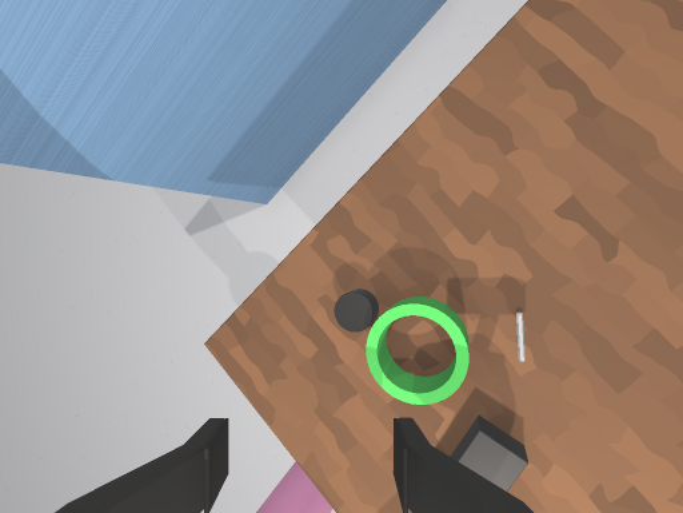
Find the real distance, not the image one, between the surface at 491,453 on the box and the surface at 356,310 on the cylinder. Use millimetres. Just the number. 187
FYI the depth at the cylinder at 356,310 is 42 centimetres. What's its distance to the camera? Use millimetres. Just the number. 420
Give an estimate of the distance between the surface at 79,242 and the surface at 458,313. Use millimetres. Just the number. 1435
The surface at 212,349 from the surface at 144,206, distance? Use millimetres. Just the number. 964
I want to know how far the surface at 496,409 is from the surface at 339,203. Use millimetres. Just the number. 274
